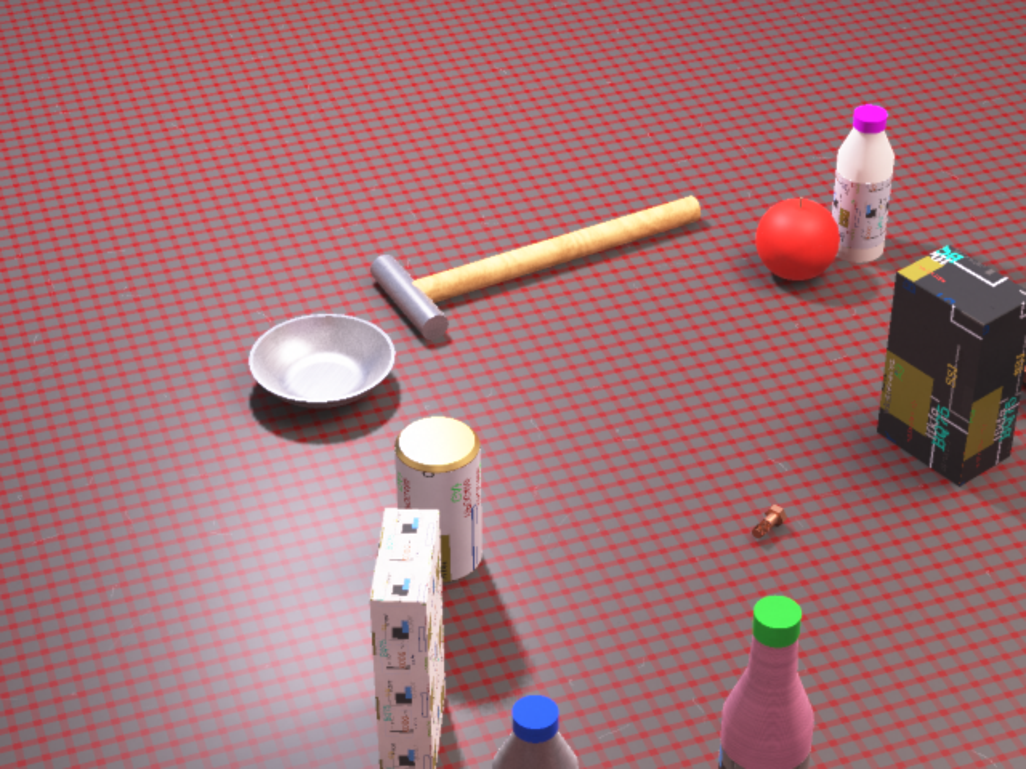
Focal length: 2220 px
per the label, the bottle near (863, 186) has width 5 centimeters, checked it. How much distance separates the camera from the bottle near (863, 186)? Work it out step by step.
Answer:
Real size = 5.0 cm (your figure)
Endpoints: (835, 180), (891, 187)
Apparent size = sqrt((891 - 835)**2 + (187 - 180)**2) = 56 px
Distance = focal length * real size / apparent size = 2220 * 5.0 / 56 = 198.2 cm
